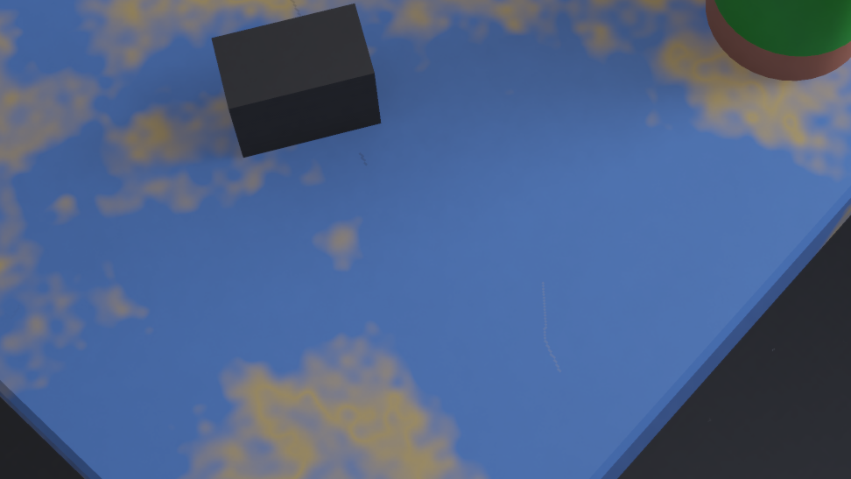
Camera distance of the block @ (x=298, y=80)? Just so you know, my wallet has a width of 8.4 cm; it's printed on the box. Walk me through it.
Real span ≈ 3.9 cm
Endpoints: (226, 98), (371, 61)
Span in the image = √((371 − 226)² + (98 − 61)²) = 150 px
Focal length ≈ 1800 px
Depth = focal length × real span / span in the image = 1800 × 3.9 / 150 = 46.8 cm
